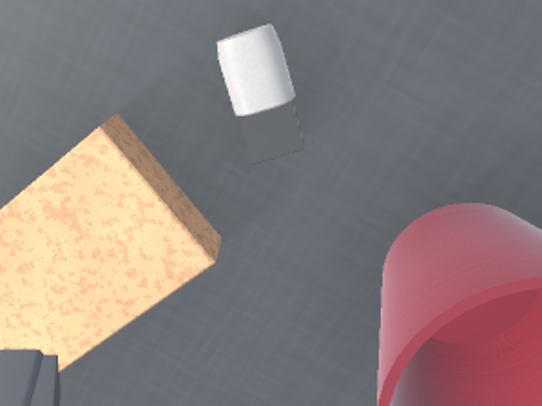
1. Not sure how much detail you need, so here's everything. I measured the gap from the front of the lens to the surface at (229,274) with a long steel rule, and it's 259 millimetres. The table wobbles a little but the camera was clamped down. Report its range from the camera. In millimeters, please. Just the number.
259
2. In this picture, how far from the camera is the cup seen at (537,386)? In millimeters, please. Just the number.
232
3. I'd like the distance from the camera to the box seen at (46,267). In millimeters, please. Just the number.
233
